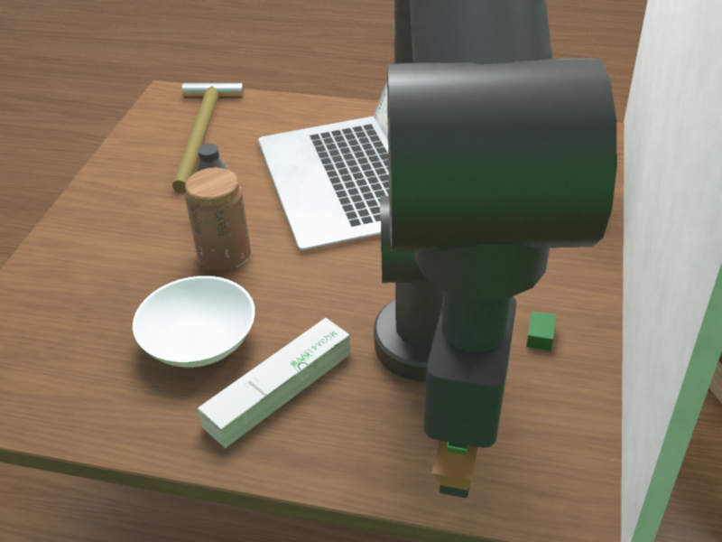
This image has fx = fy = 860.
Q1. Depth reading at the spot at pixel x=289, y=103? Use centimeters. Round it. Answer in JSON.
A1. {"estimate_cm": 158}

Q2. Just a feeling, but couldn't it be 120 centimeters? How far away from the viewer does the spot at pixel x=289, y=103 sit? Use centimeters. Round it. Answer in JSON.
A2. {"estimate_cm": 158}

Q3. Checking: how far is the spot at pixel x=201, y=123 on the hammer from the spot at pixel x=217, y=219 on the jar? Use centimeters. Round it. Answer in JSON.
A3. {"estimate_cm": 38}

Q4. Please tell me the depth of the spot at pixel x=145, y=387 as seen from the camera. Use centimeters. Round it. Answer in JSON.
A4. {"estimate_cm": 108}

